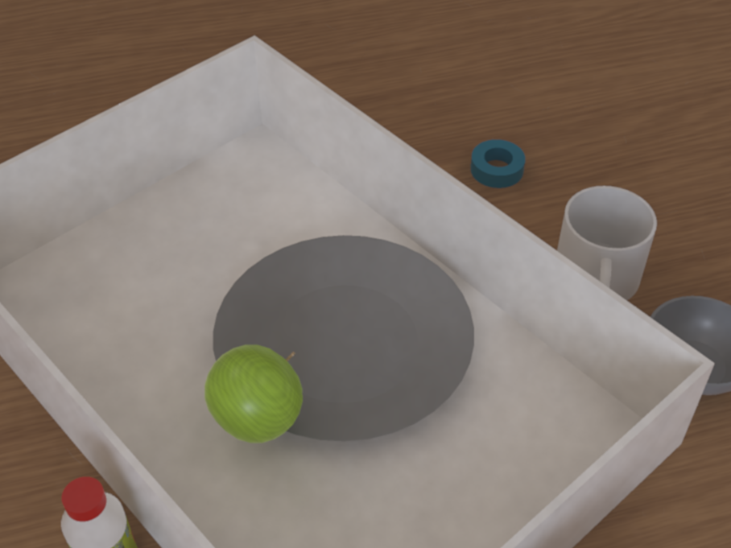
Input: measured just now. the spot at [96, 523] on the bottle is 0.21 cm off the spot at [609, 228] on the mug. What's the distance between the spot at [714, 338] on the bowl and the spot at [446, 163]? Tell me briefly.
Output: The distance is about 35.5 cm.
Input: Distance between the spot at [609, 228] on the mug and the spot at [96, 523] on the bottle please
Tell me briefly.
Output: 0.21 cm can't be right. It looks like about 58.6 cm.
